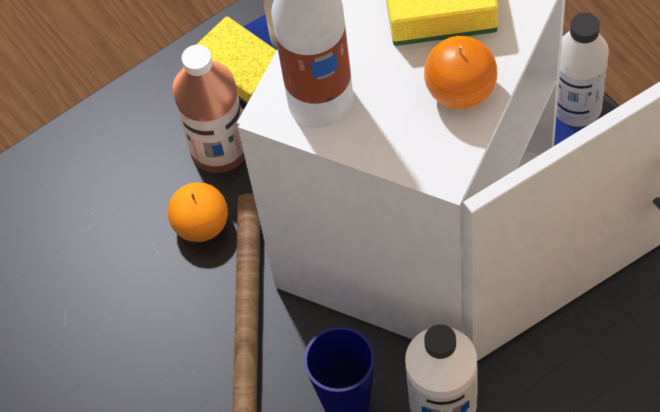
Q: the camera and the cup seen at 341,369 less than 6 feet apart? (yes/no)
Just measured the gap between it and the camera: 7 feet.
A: no
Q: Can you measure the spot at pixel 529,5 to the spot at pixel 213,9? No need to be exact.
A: It comes to 5 feet.
